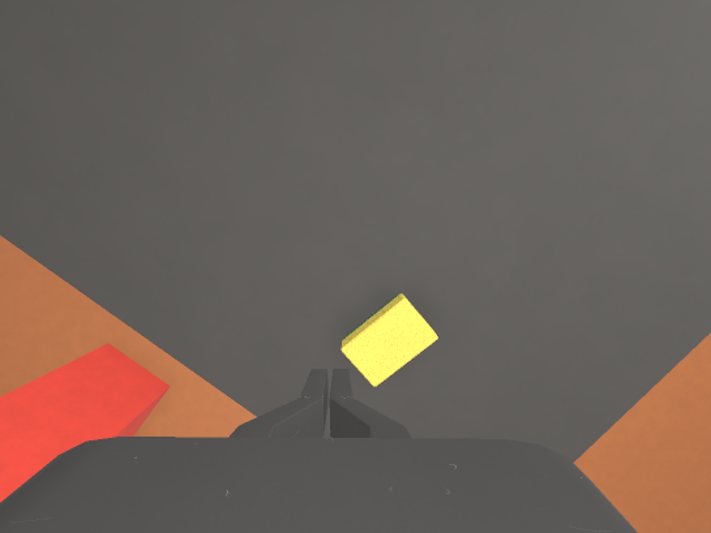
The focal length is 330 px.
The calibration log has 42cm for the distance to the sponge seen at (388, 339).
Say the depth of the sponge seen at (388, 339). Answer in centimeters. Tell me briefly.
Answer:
The answer is 42 cm.
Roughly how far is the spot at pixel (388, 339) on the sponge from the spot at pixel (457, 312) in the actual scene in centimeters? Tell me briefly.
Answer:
I get 10.9 cm.
